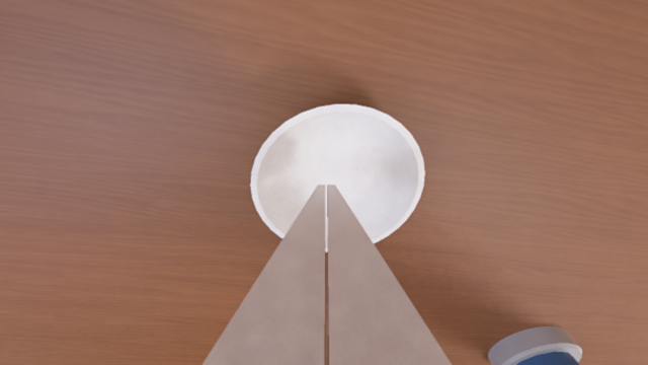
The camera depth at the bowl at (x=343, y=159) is 0.142 metres.
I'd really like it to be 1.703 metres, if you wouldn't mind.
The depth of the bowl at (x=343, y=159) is 0.142 metres.
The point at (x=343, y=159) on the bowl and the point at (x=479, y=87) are 0.08 metres apart.
